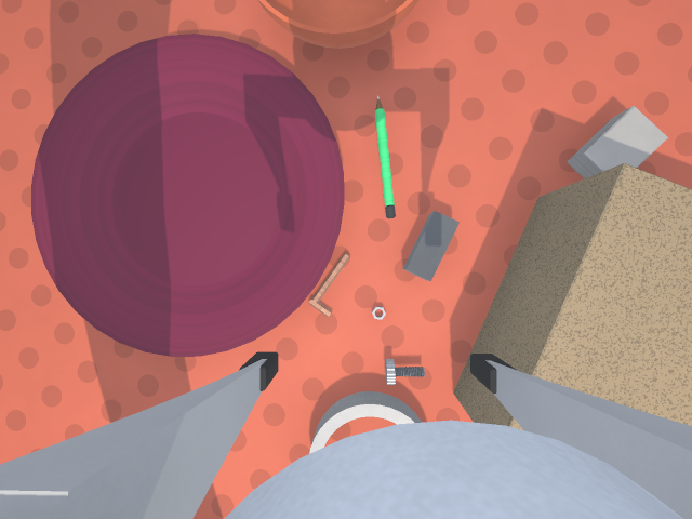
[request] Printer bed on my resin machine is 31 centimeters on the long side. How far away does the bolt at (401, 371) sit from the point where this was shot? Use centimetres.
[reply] 24.6 centimeters
